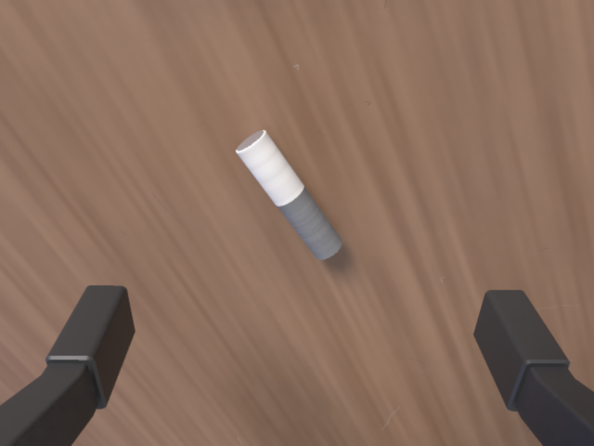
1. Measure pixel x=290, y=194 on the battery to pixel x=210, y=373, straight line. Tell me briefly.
Roughly 8.8 cm in a straight line.
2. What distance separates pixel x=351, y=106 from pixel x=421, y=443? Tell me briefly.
That's roughly 15.3 cm.
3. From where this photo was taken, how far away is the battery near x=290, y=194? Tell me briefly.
Close to 14.2 cm.
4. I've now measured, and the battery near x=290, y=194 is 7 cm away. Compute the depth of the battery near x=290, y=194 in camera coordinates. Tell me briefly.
From what you told me, 7 cm.
